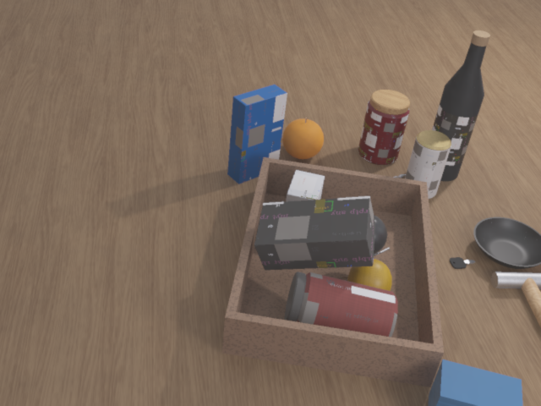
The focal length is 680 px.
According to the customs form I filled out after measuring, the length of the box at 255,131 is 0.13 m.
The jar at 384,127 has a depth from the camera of 0.98 m.
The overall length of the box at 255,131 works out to 0.13 m.
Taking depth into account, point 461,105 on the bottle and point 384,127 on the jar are 0.11 m apart.
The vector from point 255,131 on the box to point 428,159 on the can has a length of 0.24 m.
